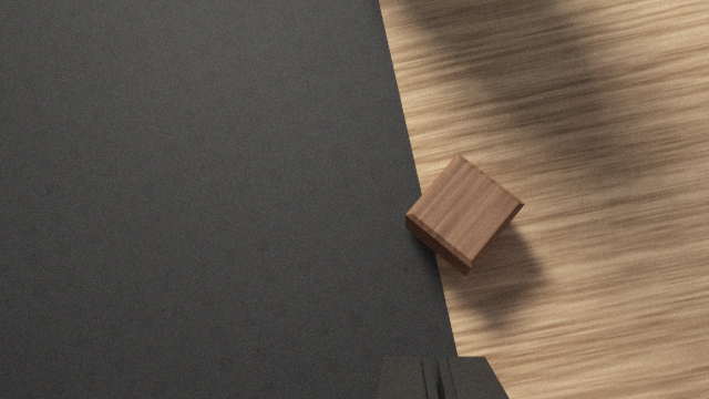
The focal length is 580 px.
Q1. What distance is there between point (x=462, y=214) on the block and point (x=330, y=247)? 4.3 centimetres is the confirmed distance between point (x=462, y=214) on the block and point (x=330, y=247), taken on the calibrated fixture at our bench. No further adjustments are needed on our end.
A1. 4.3 centimetres

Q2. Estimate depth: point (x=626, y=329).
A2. 15.7 centimetres

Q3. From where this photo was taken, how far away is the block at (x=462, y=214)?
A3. 14.6 centimetres

